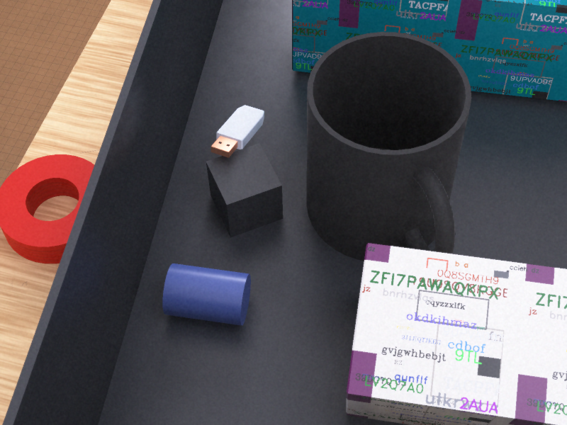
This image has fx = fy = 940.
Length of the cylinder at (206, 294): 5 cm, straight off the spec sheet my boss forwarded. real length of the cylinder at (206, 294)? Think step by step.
Real size ~ 5.0 cm (from the question)
So the length is 5.0 cm.
